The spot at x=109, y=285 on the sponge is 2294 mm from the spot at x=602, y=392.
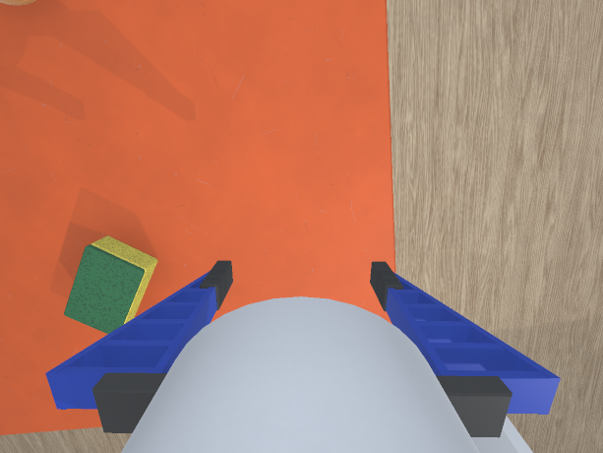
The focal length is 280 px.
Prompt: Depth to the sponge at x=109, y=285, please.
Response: 297 mm

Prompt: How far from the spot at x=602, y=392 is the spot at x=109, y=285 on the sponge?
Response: 2294 mm

